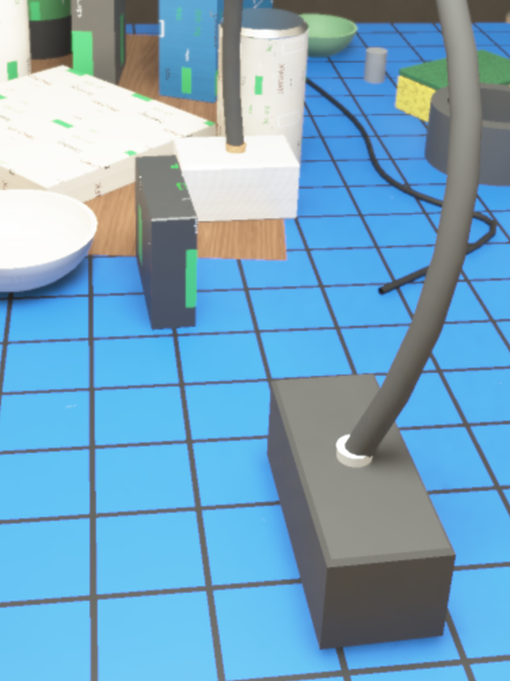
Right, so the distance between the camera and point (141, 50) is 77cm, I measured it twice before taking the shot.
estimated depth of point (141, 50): 77cm
